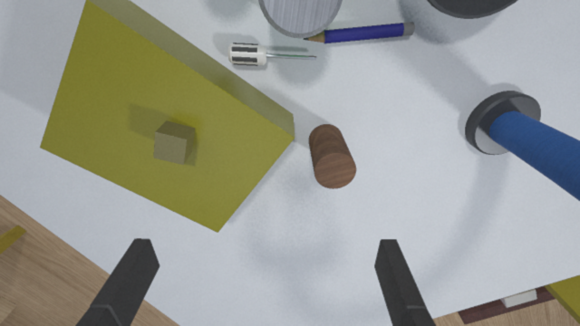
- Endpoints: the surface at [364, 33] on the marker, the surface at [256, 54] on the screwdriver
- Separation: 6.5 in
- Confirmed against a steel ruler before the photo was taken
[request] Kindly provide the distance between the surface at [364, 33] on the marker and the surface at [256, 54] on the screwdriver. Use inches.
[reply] 6.5 in
